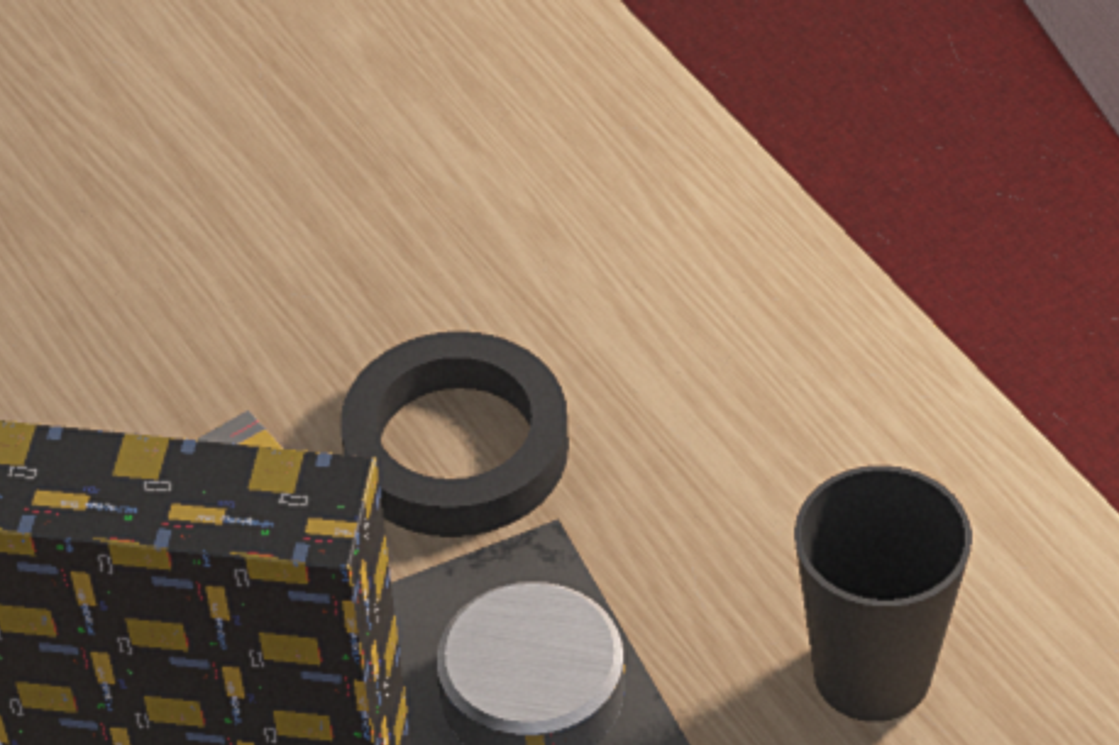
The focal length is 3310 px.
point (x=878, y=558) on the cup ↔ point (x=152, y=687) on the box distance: 0.38 m
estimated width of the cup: 0.07 m
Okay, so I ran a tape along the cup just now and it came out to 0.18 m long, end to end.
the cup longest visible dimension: 0.18 m
